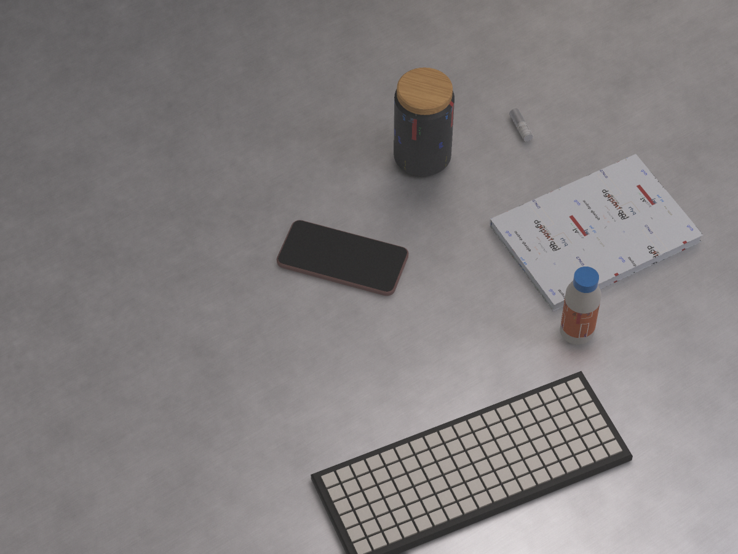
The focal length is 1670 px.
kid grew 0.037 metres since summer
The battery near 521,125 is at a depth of 2.3 metres.
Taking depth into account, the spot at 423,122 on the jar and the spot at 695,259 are 0.4 metres apart.
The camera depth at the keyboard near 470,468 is 2 metres.
